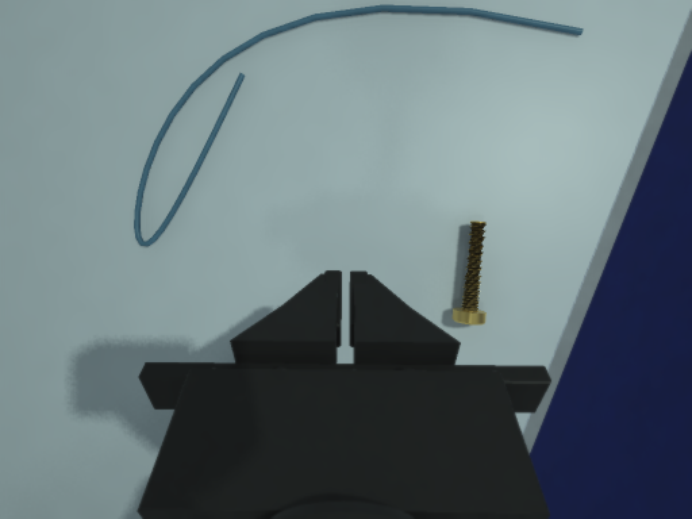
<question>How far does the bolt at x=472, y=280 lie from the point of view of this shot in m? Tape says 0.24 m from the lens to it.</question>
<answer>0.24 m</answer>
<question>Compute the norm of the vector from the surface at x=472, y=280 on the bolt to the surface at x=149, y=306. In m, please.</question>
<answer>0.21 m</answer>
